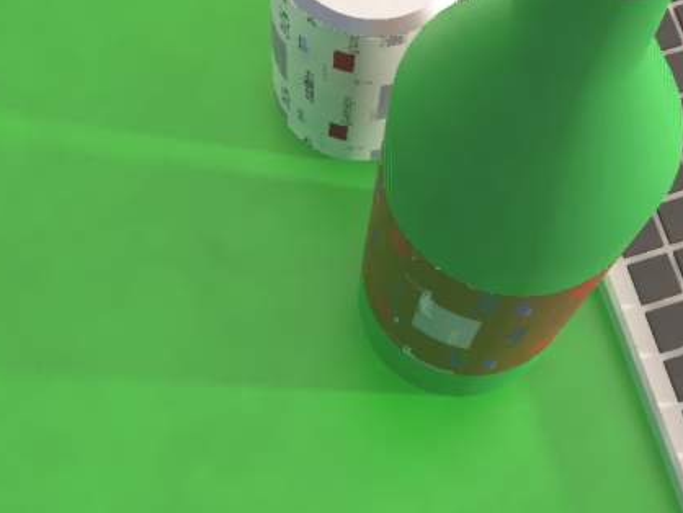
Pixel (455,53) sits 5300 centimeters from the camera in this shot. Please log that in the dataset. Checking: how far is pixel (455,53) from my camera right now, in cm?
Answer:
About 32.2 centimeters, going by the photo. Is 5300 centimeters a typo?
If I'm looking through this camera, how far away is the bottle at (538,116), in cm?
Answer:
About 30.5 centimeters from the camera.
